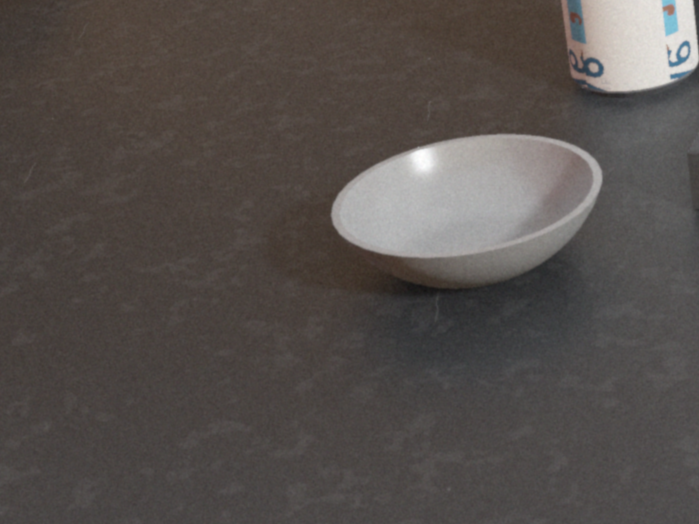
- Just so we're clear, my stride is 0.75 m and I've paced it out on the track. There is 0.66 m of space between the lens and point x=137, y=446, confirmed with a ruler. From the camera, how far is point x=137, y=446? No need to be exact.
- 0.66 m.
